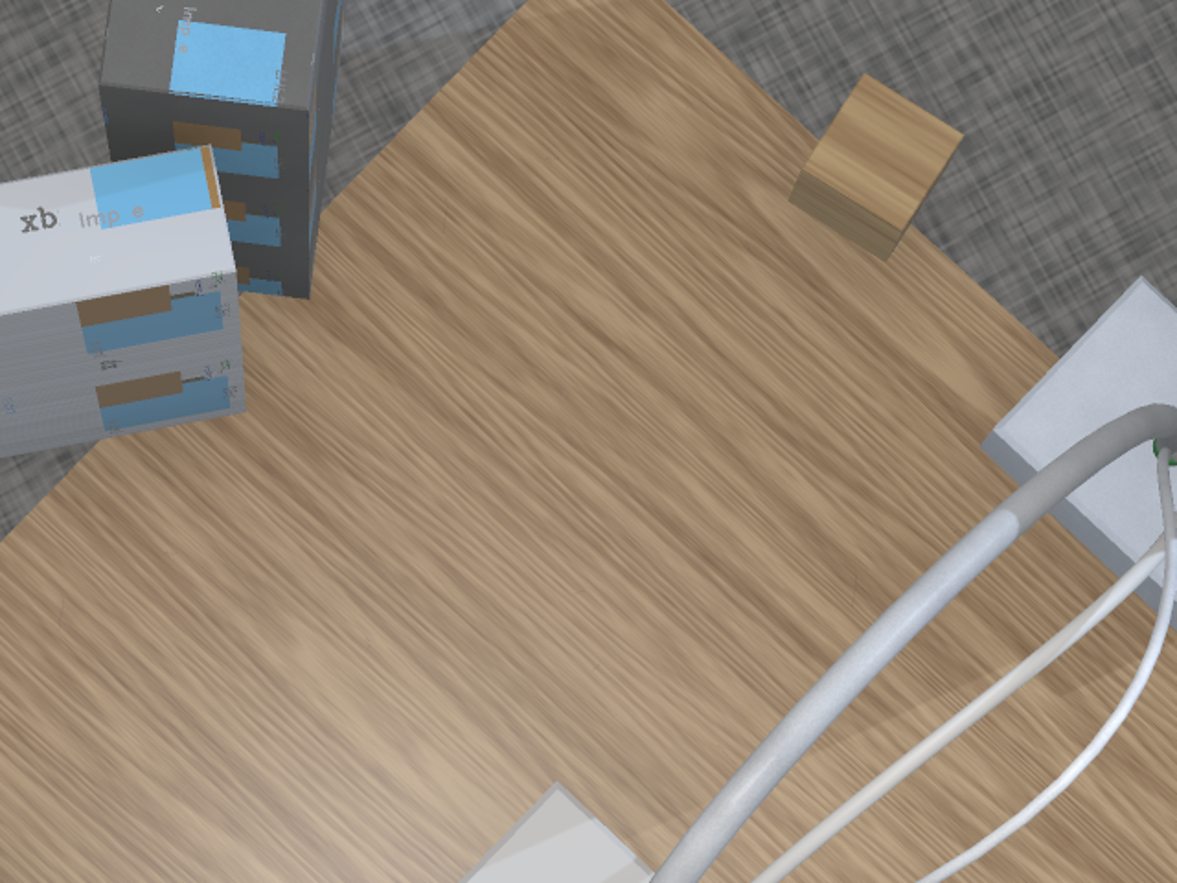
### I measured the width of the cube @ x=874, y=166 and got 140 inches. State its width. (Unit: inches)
I think there's been a mix-up: it looks like 1.5 inches, not 140 inches.

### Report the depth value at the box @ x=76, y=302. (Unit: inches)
44.5 inches, roughly.

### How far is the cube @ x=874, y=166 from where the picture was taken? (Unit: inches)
50.3 inches or so.

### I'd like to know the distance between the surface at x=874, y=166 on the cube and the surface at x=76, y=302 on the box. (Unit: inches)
The distance is about 11.5 inches.

